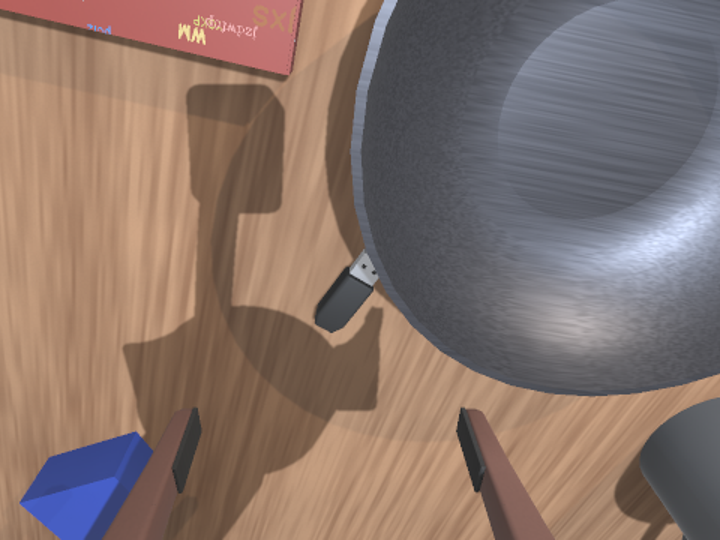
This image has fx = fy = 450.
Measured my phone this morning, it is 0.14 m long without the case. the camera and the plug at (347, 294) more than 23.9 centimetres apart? no
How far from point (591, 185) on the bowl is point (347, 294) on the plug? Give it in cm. I get 10.7 centimetres.
